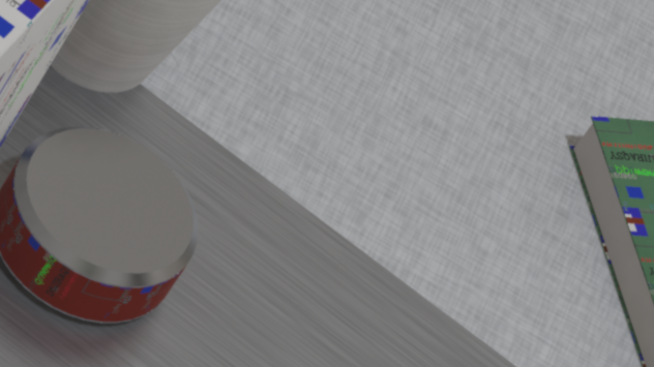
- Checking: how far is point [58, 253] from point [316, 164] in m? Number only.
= 0.19
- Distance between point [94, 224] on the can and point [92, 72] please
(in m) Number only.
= 0.11
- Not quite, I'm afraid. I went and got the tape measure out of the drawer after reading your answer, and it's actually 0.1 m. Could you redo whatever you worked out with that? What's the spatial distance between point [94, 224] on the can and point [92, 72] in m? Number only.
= 0.1
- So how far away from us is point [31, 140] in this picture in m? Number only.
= 1.75
